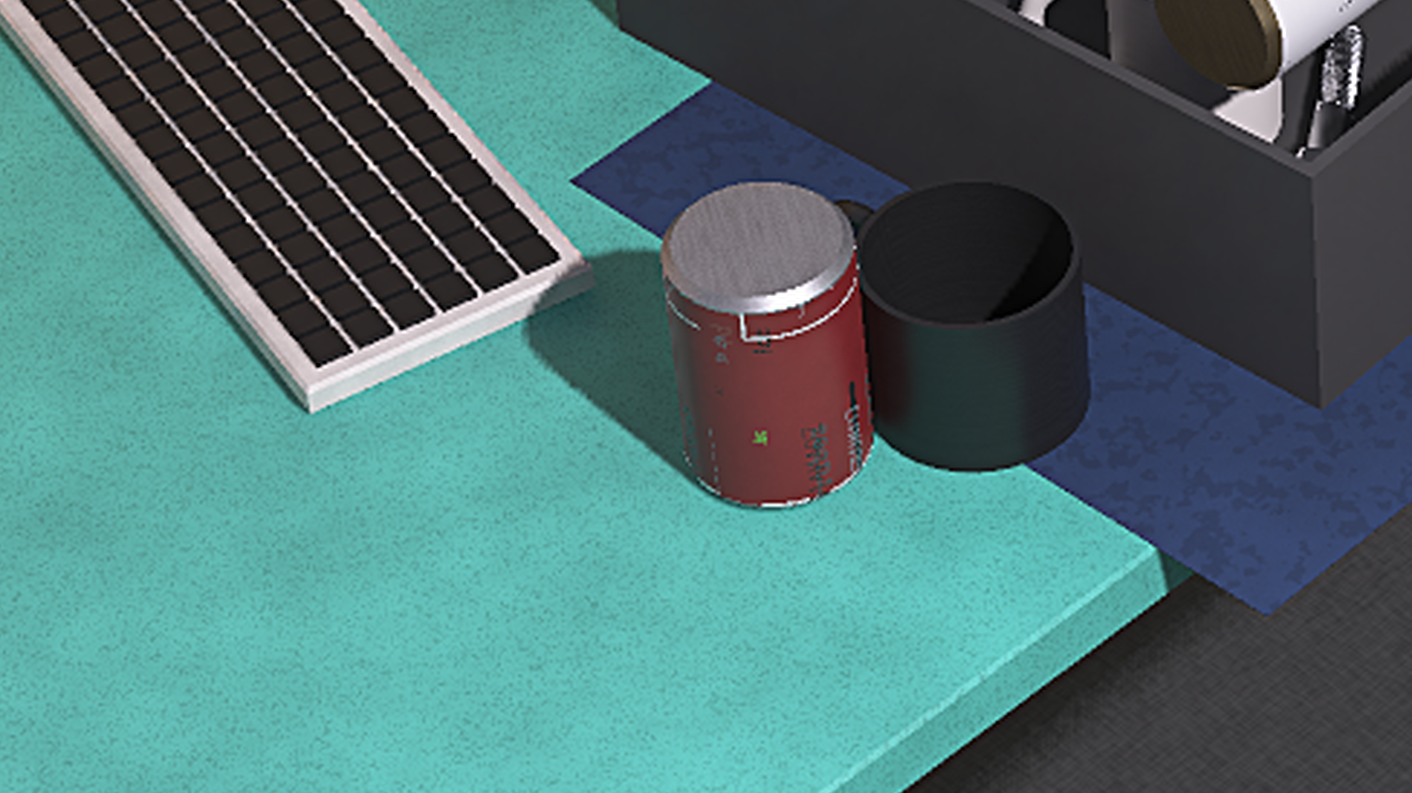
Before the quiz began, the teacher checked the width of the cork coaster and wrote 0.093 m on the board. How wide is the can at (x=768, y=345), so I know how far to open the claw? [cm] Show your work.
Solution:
Depth: about 244.4 cm
Edge pixels: (675, 356), (862, 333)
Size in the image = sqrt((862 - 675)^2 + (356 - 333)^2) = 188 px
Focal length: about 6420 px
Real size = depth * size in the image / focal length = 244.4 * 188 / 6420 = 7.2 cm
